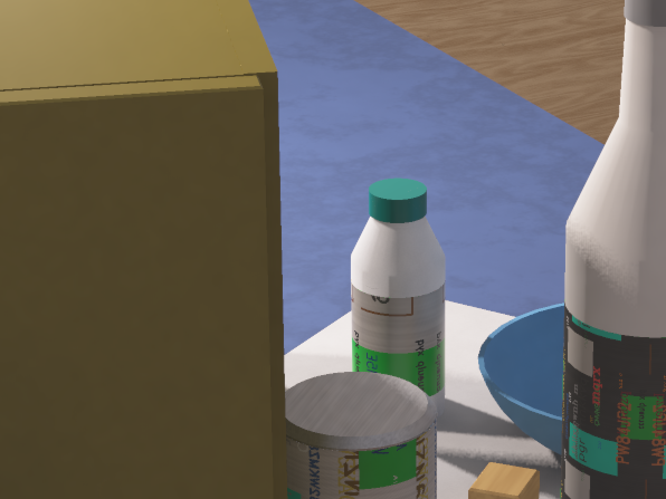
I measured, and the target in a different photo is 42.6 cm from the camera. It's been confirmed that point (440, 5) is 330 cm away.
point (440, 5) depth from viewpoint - 330 cm
